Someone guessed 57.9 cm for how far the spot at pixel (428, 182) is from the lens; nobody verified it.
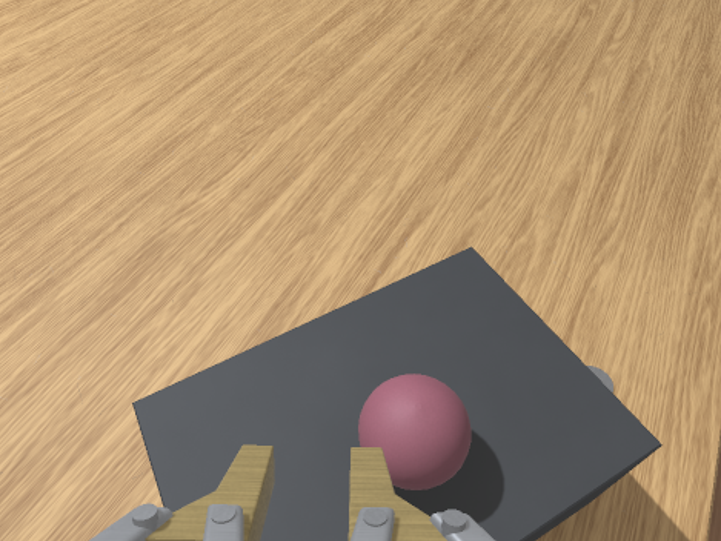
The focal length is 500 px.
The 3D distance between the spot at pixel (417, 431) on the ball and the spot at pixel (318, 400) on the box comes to 6.4 cm.
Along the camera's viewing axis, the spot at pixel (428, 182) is 45.1 cm out.
